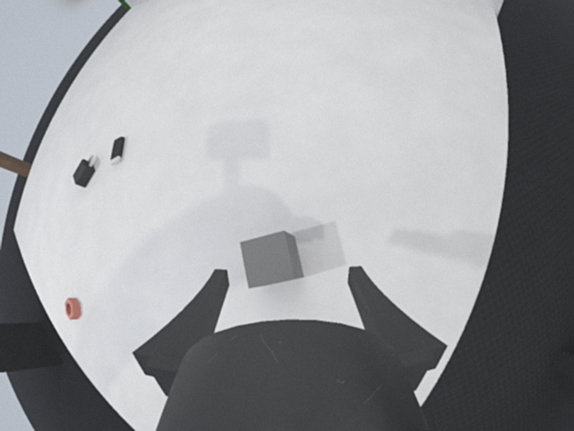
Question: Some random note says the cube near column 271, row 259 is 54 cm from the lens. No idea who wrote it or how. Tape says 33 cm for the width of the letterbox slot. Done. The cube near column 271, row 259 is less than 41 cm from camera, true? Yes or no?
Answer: Yes

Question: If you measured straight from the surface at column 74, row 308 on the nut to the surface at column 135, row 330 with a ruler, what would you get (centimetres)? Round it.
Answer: About 15 cm

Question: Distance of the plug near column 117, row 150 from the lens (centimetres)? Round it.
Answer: About 31 cm

